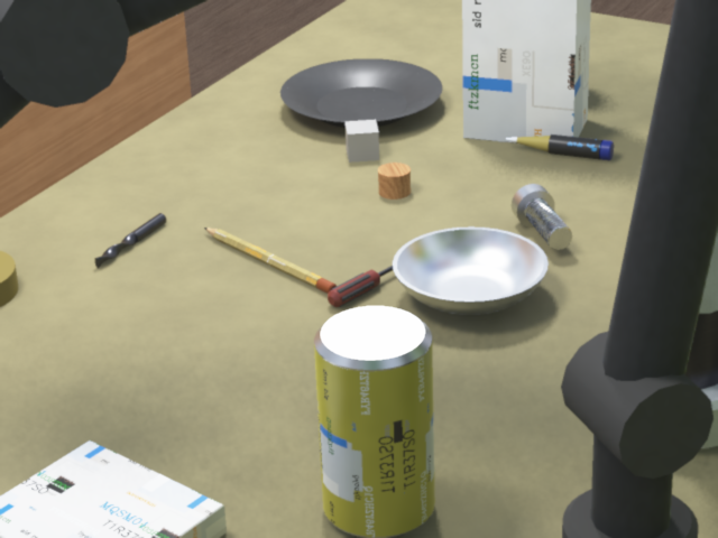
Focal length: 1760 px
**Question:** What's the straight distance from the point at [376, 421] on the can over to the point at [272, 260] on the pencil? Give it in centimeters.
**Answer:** 35.1 cm

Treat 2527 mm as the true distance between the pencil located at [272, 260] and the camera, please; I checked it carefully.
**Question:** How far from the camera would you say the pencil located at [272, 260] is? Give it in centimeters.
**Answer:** 252.7 cm

